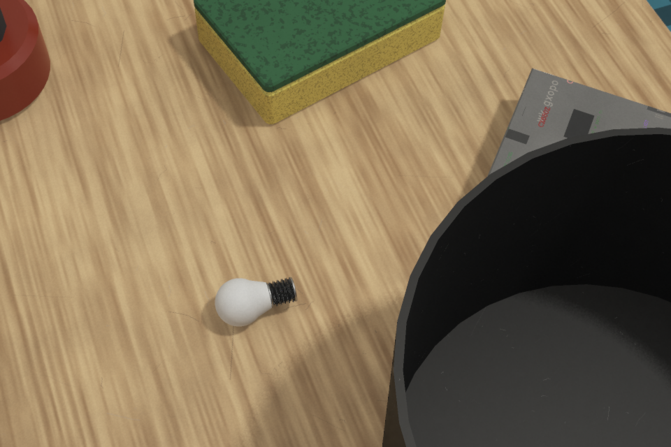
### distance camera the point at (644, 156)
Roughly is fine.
around 14in

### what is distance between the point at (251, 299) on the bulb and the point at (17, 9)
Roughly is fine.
around 8in

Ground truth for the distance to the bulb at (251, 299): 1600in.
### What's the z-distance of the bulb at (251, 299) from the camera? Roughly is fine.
Roughly 17in. The 1600in figure must have the wrong number or unit.

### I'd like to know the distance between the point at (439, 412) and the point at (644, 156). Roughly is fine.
around 5in

